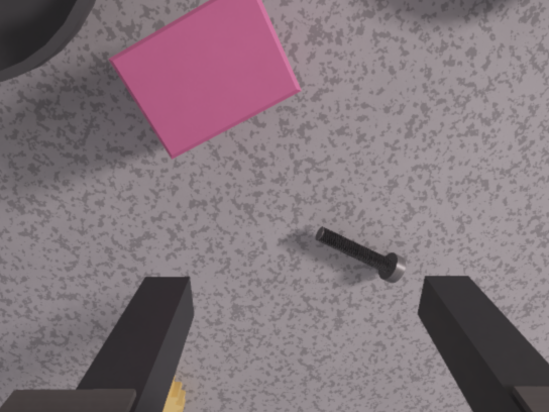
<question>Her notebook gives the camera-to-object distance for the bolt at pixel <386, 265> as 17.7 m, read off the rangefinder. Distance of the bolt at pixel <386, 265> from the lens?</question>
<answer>That 17.7 m doesn't fit this picture. I'd estimate 17.7 cm.</answer>
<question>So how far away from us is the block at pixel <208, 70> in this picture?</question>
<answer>Around 10.6 cm.</answer>
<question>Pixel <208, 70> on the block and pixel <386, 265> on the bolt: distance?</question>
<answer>That's roughly 12.6 cm.</answer>
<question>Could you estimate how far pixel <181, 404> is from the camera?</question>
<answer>The depth is 20.4 cm.</answer>
